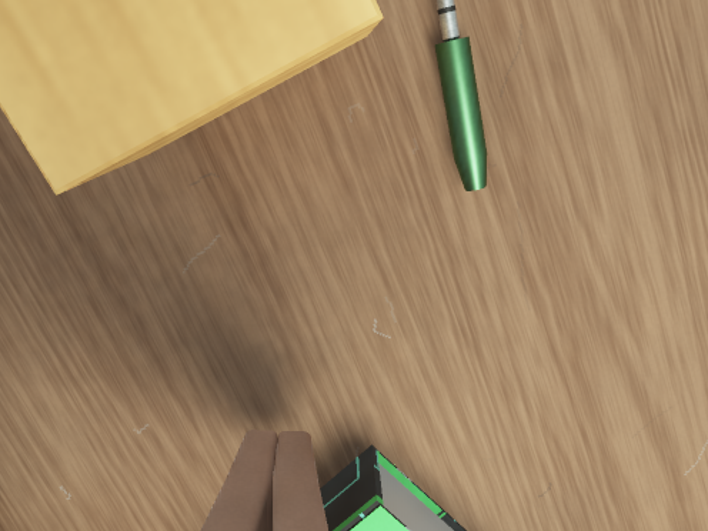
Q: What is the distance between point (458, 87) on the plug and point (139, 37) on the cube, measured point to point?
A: 2.7 inches
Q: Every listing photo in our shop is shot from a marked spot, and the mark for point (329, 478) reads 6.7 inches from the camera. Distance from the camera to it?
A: 6.7 inches
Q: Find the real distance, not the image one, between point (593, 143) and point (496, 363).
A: 2.1 inches
